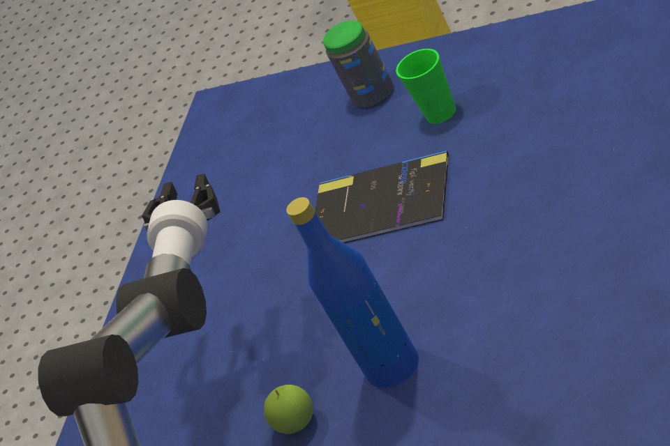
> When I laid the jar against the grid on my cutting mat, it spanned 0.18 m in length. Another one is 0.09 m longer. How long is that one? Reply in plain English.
That comes to 0.27 m.
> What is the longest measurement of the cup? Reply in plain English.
0.15 m end to end.
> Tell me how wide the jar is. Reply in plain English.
0.09 m wide.
